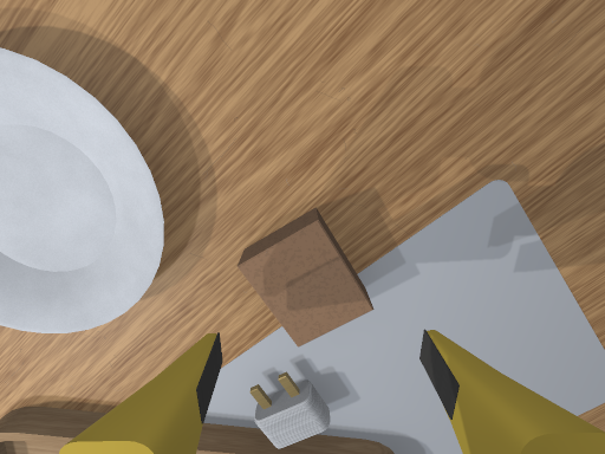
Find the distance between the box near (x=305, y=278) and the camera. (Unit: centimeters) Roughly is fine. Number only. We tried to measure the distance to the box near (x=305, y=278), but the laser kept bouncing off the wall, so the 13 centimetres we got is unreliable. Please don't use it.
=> 16
